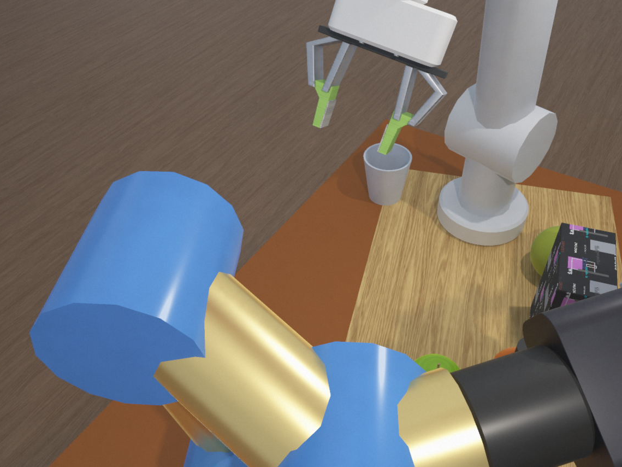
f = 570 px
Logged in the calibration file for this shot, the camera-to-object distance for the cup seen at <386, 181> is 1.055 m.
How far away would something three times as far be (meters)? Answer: 3.165
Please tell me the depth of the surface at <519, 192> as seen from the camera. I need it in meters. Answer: 1.061
